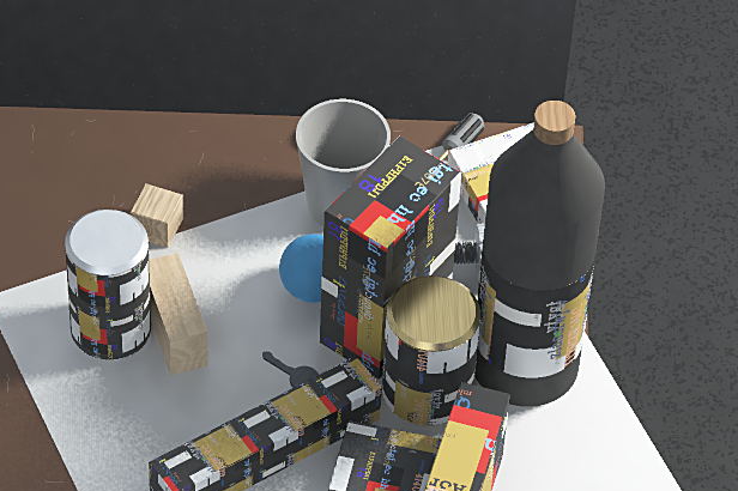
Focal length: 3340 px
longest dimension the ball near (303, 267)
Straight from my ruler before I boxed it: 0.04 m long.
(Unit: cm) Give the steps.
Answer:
Physical size ≈ 4.0 cm (given)
So the length is 4.0 cm.
